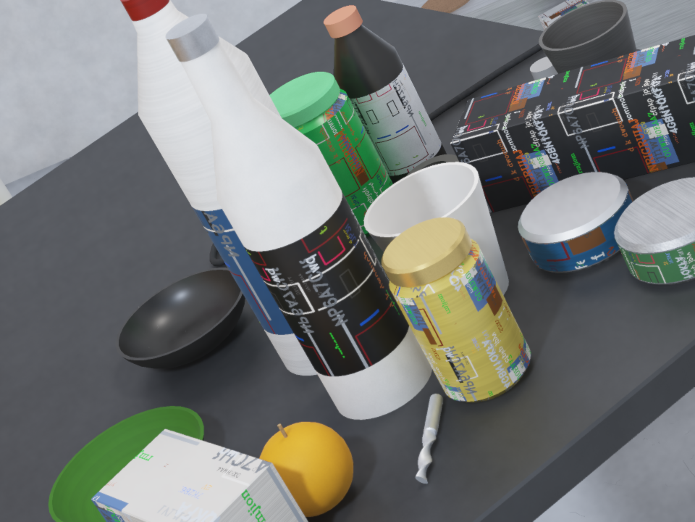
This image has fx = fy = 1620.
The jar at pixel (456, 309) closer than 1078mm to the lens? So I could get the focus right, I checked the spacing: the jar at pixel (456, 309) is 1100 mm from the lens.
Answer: No
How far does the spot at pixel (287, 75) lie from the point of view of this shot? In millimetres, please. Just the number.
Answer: 1849
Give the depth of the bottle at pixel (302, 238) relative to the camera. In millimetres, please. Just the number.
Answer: 1116
